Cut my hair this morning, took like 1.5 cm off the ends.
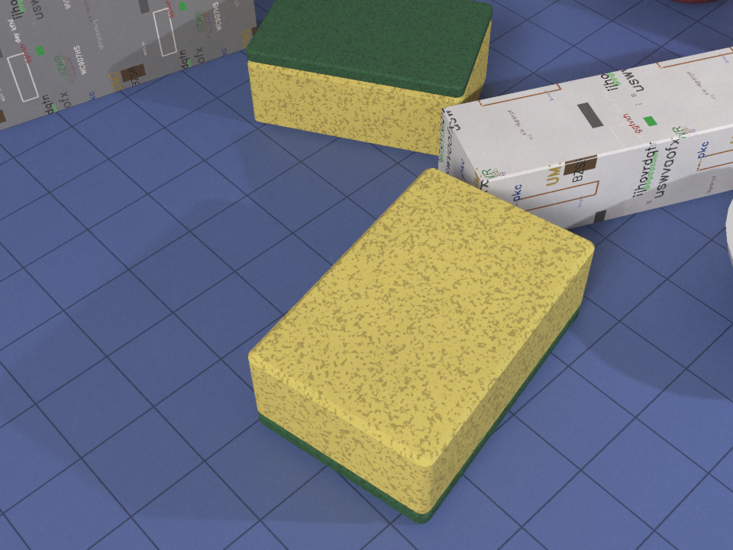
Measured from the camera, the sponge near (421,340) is 31 cm away.
